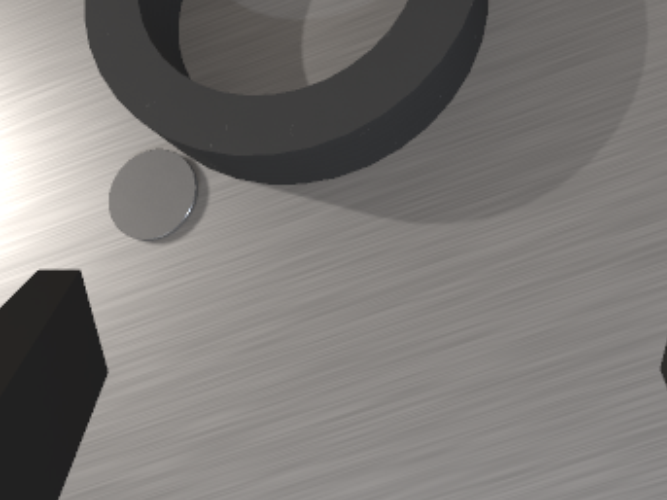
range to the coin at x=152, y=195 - 199 mm.
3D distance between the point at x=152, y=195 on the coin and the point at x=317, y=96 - 58 mm.
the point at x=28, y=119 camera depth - 217 mm.
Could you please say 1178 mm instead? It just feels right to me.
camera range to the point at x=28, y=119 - 217 mm.
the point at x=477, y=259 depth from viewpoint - 175 mm.
